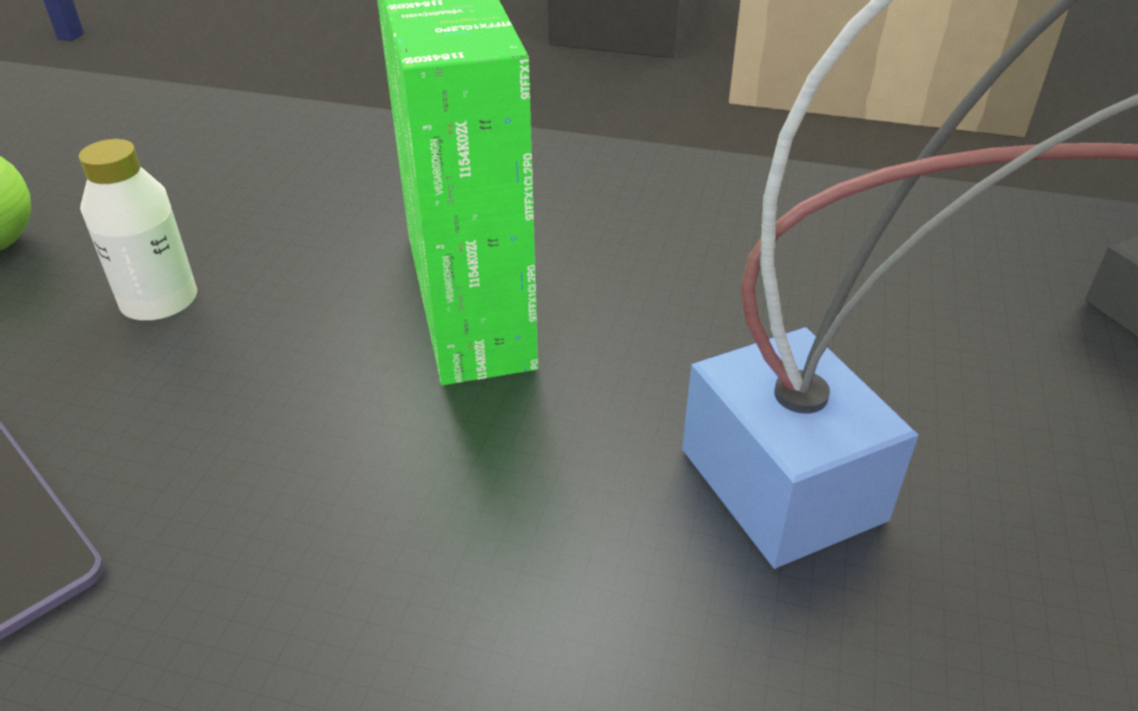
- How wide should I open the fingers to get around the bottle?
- It measures about 4.7 cm.
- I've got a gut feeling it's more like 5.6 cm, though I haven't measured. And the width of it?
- roughly 4.7 cm
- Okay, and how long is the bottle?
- Roughly 11.2 cm at its longest.
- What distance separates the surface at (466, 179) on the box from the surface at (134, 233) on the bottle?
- That's roughly 22.6 cm.
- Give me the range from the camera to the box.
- It's roughly 47 cm from the lens.
